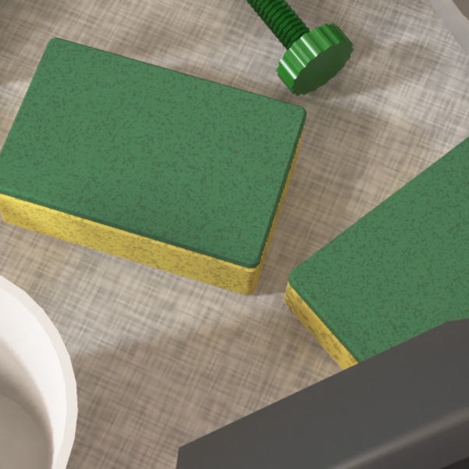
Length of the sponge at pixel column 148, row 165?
9.7 centimeters
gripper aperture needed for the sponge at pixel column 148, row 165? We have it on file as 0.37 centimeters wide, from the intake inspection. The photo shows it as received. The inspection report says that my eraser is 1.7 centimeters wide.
That 0.37 centimeters doesn't fit this picture. I'd estimate 6.8 centimeters.
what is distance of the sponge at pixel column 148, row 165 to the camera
39 centimeters
